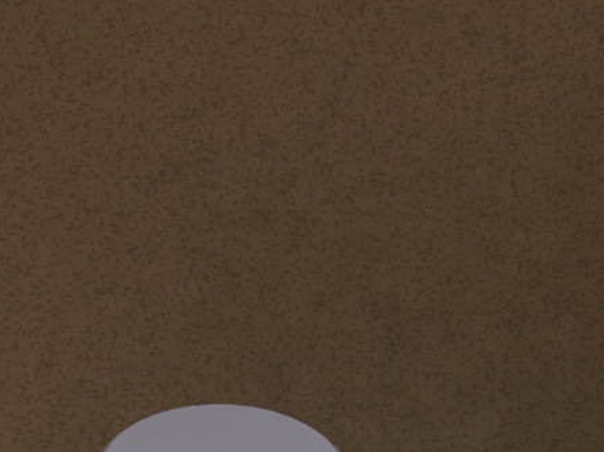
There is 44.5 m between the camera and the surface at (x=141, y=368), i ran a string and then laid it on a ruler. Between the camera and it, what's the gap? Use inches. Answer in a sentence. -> That 44.5 m doesn't fit this picture. I'd estimate 44.5 inches.
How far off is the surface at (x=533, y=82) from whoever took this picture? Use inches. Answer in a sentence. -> I'd say 42.6 inches.
